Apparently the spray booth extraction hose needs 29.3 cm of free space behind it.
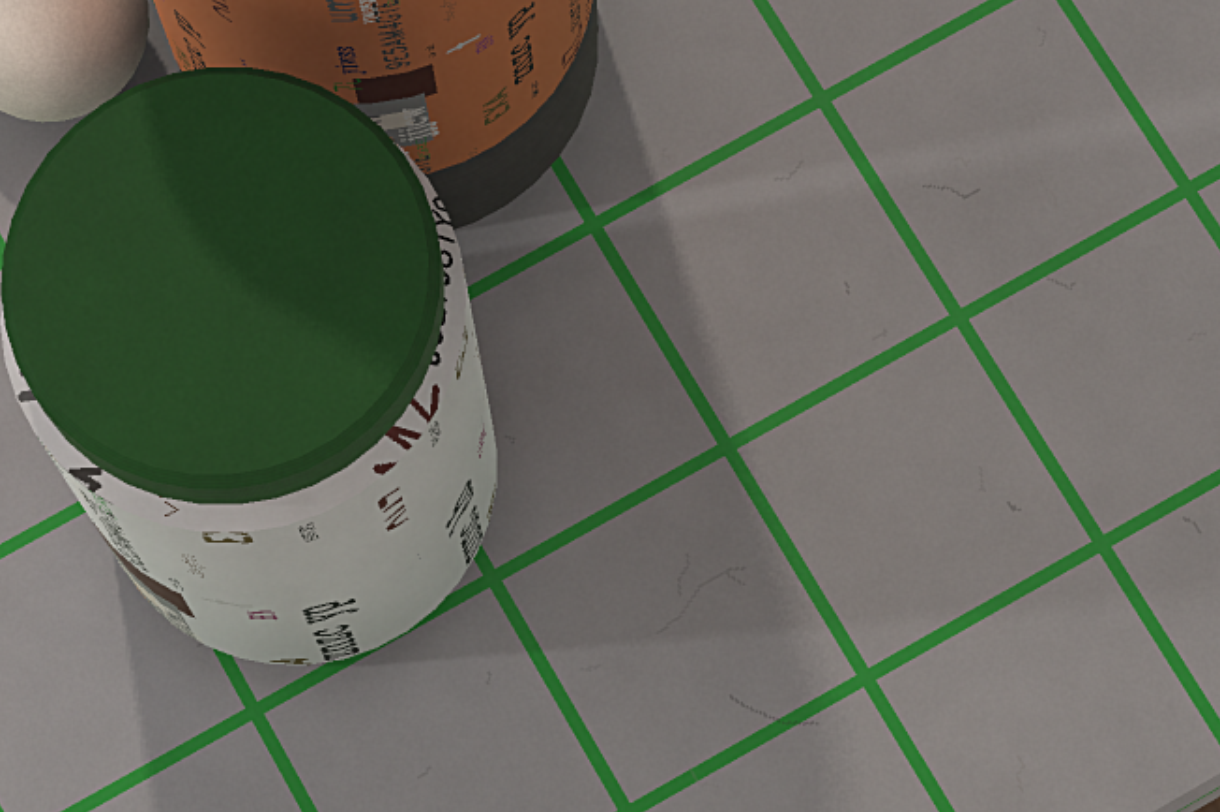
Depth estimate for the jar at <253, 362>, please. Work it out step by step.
Real size: about 7.9 cm
Opposite edges: (23, 410), (474, 326)
Size in pixels = sqrt((474 - 23)^2 + (410 - 326)^2) = 459 px
Focal length: about 3770 px
Depth = focal length * real size / size in pixels = 3770 * 7.9 / 459 = 64.9 cm
